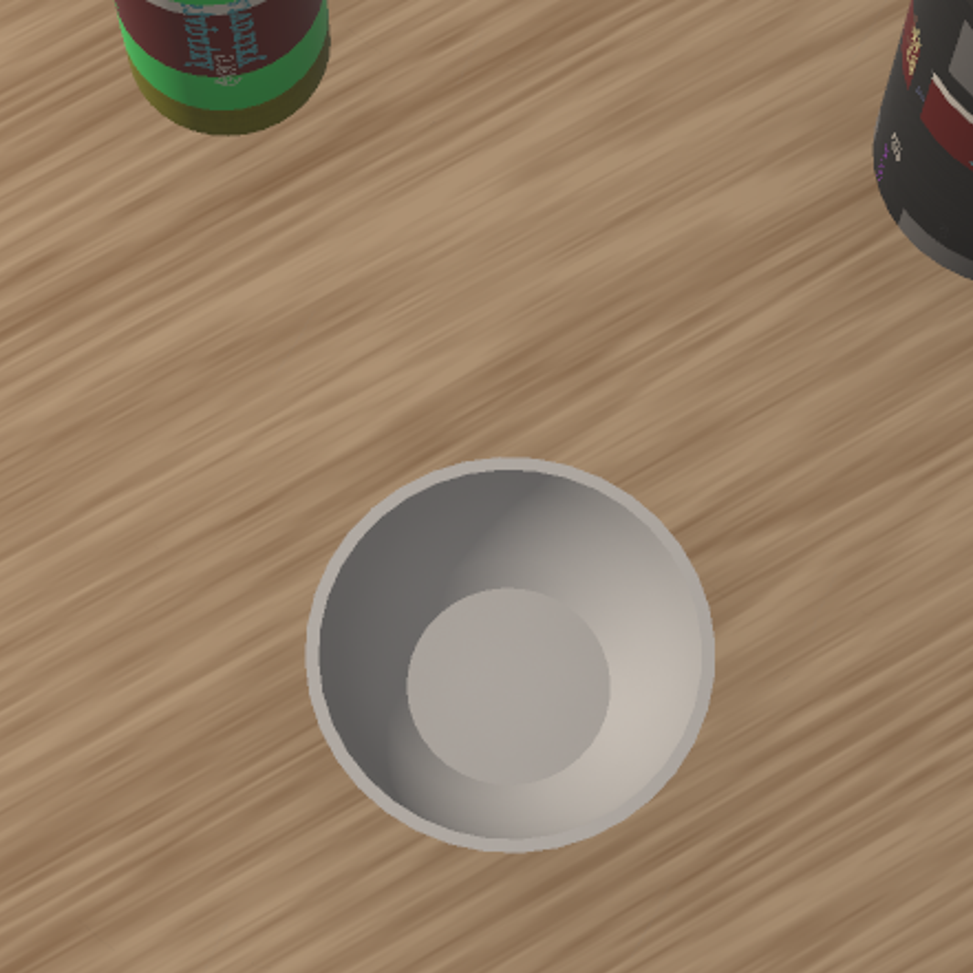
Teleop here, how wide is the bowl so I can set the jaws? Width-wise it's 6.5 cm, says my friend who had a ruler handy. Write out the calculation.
Physical span = 6.5 cm (given)
No estimate is needed, so the answer is 6.5 cm.
